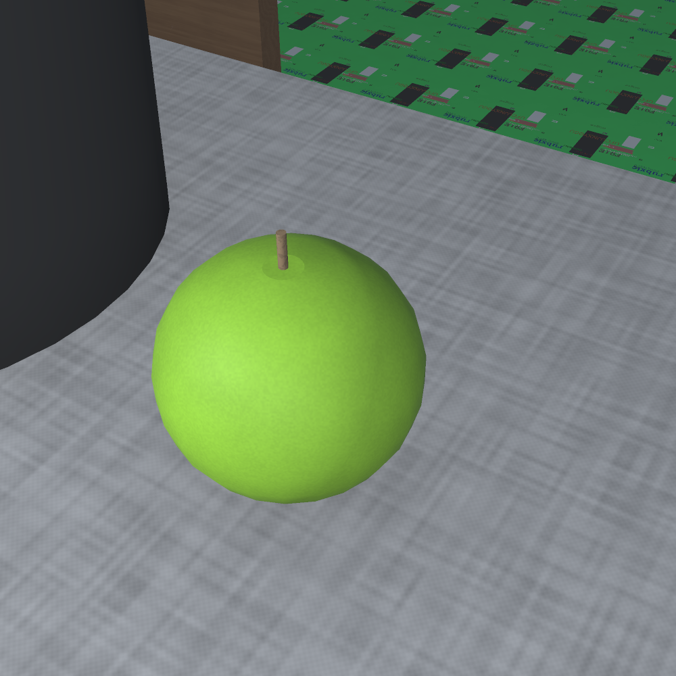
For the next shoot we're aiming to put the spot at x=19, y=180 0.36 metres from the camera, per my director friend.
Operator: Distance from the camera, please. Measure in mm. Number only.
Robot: 274
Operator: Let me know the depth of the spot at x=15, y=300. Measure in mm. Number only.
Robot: 295
